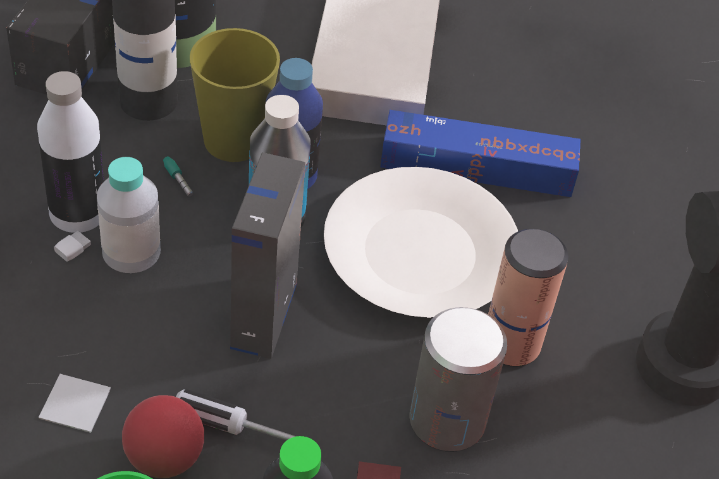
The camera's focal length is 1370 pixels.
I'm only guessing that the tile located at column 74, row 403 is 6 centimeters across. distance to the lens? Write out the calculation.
Physical size ≈ 4.6 cm
Edges: (49, 396), (101, 410)
Size in pixels = √((101 − 49)² + (410 − 396)²) = 54 px
Depth = focal length × physical size ÷ size in pixels = 1370 × 4.6 ÷ 54 = 116.7 cm
